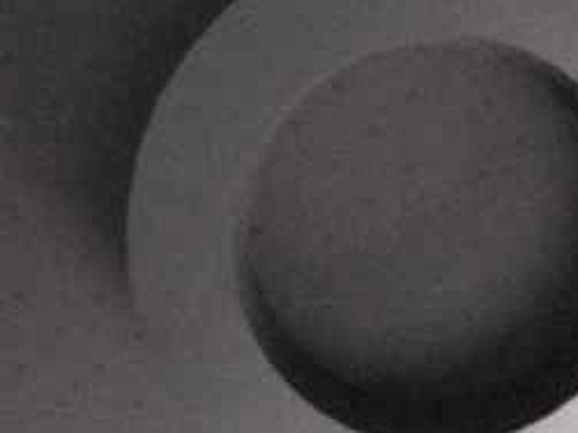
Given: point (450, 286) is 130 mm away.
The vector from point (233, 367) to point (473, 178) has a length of 49 mm.
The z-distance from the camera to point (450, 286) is 130 mm.
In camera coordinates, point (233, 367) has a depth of 115 mm.
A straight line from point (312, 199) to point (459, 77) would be 31 mm long.
